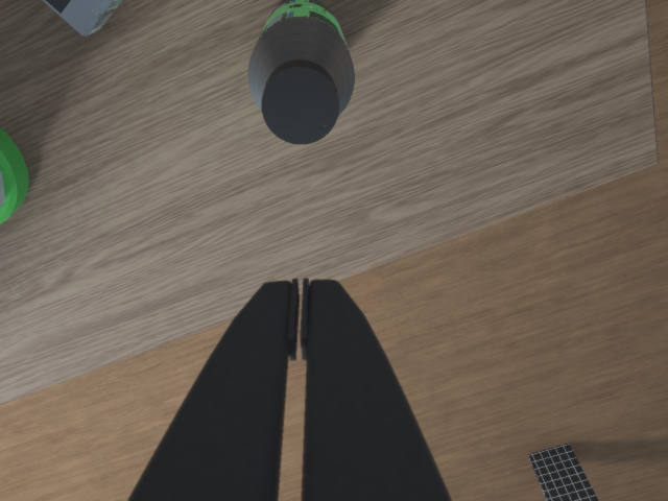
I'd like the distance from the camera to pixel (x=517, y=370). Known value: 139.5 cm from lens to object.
139.5 cm
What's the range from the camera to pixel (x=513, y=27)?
Around 32.6 cm
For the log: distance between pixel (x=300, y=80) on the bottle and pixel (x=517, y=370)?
Around 136.7 cm
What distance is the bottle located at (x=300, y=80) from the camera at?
Around 19 cm
